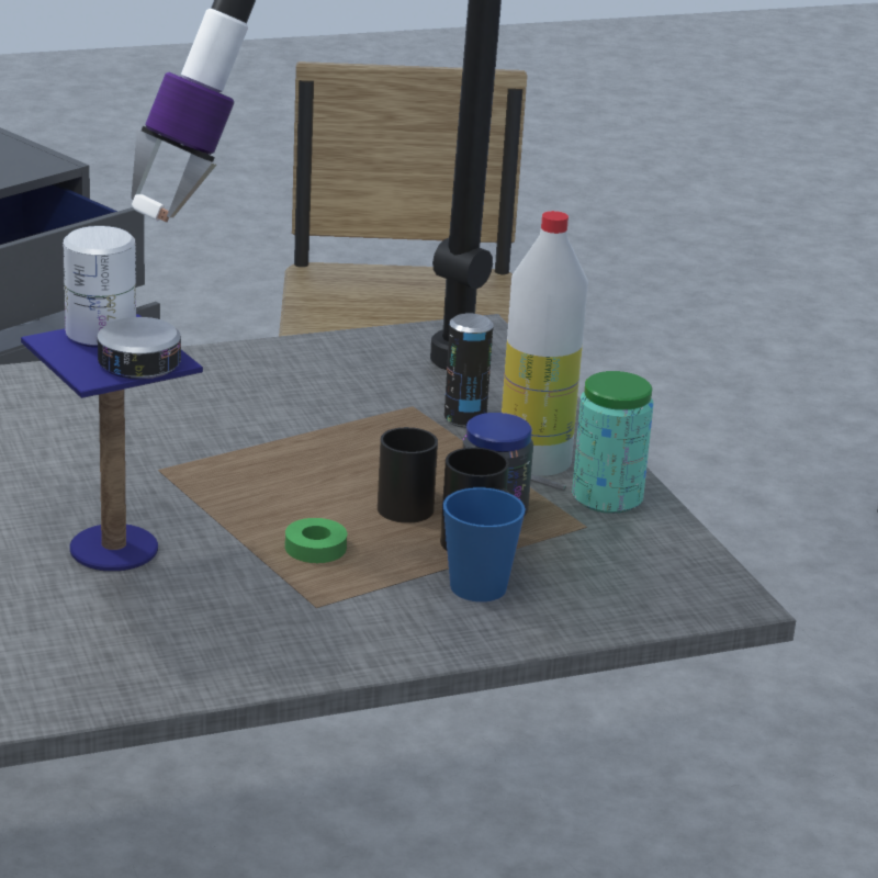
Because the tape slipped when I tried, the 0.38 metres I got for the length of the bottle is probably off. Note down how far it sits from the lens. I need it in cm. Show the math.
Physical size ≈ 31.9 cm
Endpoints: (532, 474), (556, 210)
Size in the image = √((556 − 532)² + (474 − 210)²) = 265 px
Focal length ≈ 2150 px
Depth = focal length × physical size ÷ size in the image = 2150 × 31.9 ÷ 265 = 258.8 cm
